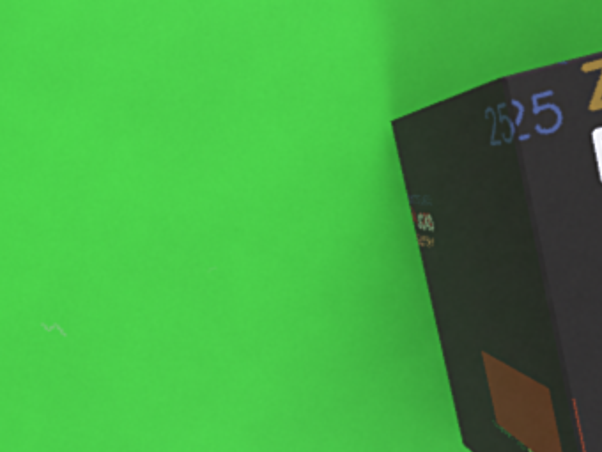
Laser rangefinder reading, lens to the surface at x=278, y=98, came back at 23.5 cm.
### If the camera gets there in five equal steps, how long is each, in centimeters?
It works out to 4.7 cm.

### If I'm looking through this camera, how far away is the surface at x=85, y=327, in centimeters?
The depth is 23 cm.

